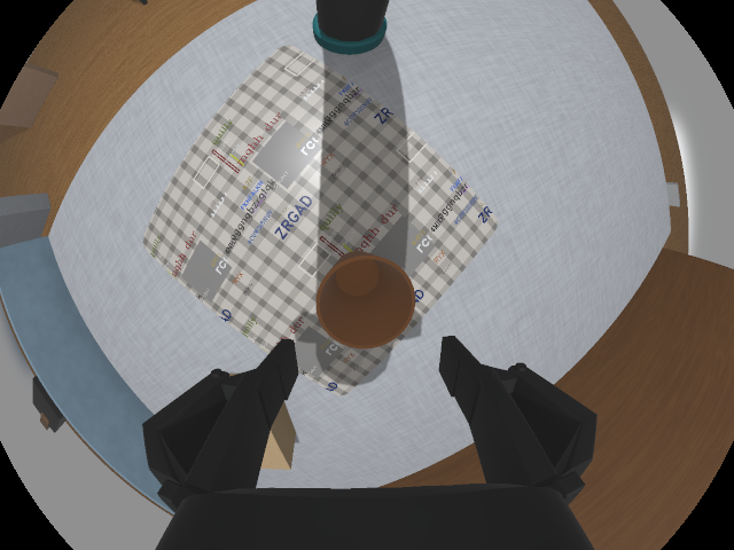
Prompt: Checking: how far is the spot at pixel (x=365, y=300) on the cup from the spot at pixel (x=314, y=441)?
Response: 27.7cm

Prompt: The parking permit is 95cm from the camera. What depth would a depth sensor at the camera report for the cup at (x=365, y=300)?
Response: 27.5cm

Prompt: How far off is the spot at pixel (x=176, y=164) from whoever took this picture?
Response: 22.5cm

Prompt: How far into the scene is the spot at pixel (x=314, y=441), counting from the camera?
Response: 35cm

